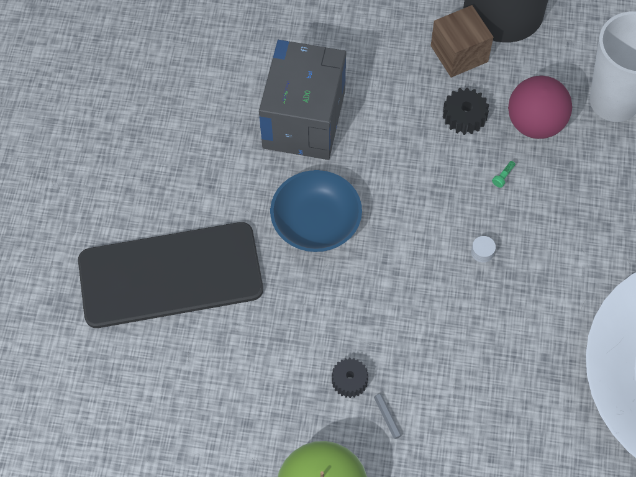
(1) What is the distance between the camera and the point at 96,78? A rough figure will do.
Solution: Approximately 114 cm.
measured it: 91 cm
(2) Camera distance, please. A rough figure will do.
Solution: According to the information above, 91 cm.
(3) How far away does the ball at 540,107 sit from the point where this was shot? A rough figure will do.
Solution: Depth: 85 cm.
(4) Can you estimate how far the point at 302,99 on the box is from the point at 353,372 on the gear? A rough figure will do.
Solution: Straight line: 19 cm.
